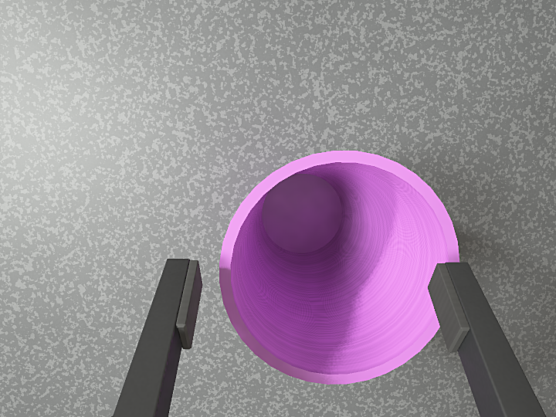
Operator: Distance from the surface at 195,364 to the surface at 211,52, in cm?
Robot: 15.8 cm.
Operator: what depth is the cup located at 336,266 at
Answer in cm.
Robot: 18.1 cm.
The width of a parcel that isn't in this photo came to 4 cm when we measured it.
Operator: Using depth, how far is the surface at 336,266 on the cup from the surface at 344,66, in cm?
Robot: 9.5 cm.
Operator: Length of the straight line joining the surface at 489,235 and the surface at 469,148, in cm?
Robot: 4.7 cm.
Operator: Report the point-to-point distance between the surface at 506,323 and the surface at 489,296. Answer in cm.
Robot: 1.9 cm.
